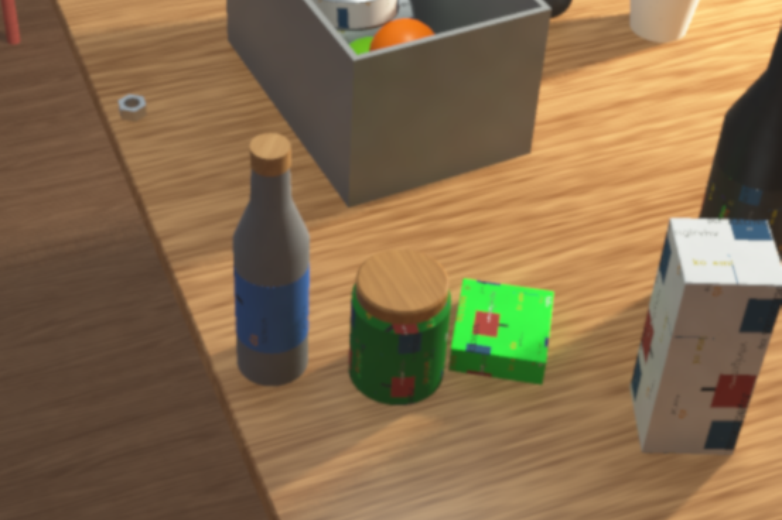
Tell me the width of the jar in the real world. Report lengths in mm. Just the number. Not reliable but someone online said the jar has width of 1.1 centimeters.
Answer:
77
